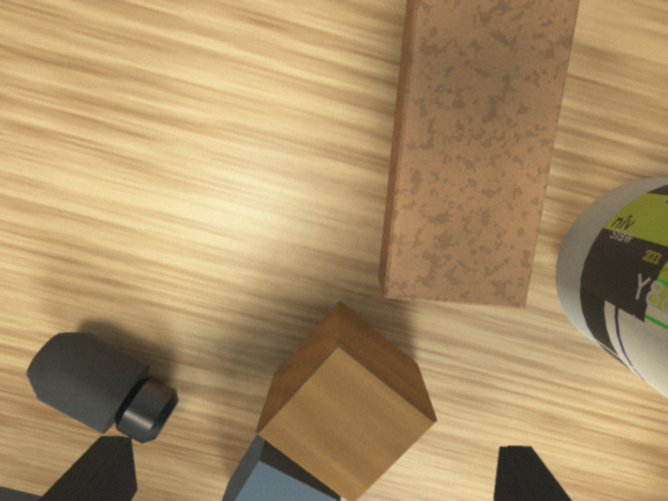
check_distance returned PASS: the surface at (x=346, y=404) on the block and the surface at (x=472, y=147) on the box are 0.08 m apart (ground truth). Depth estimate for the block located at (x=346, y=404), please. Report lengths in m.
0.127 m
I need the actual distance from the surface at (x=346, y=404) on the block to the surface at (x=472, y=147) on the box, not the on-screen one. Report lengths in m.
0.08 m
